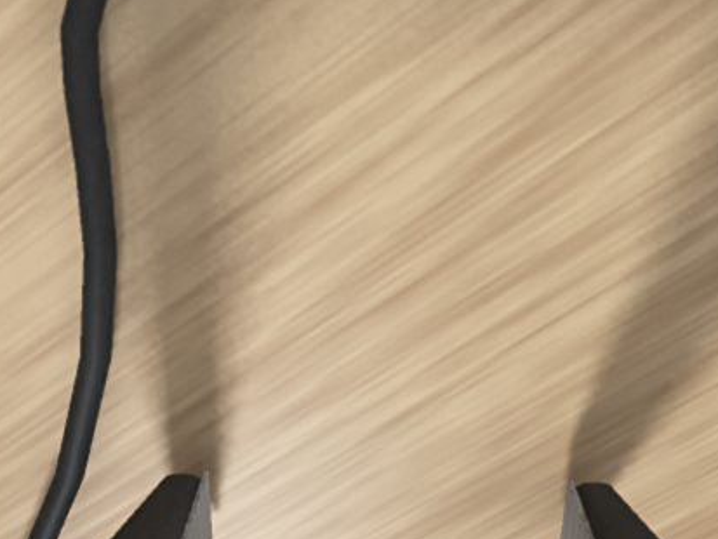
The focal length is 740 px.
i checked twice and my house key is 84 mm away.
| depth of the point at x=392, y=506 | 136 mm. |
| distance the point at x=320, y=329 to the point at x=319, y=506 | 36 mm. |
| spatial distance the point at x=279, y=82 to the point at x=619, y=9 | 48 mm. |
